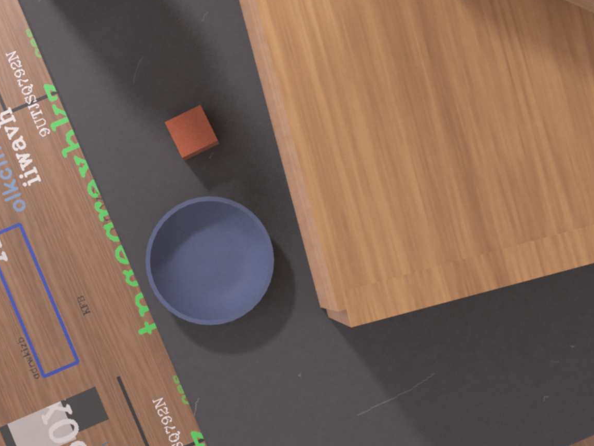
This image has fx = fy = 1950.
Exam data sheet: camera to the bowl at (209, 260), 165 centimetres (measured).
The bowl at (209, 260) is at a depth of 165 centimetres.
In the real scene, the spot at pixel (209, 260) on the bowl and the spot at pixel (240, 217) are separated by 5 centimetres, point to point.
